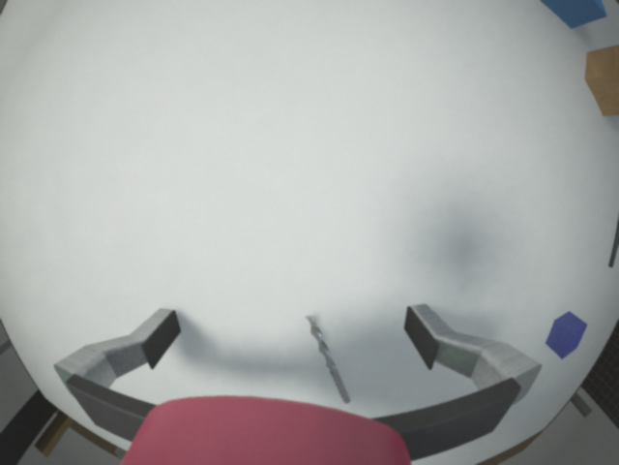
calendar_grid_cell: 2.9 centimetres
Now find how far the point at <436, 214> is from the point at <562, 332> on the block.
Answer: Around 15.8 centimetres, point to point.
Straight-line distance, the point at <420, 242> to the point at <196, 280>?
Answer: My estimate is 9.6 centimetres.
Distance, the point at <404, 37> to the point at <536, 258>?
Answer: They're about 13.2 centimetres apart.
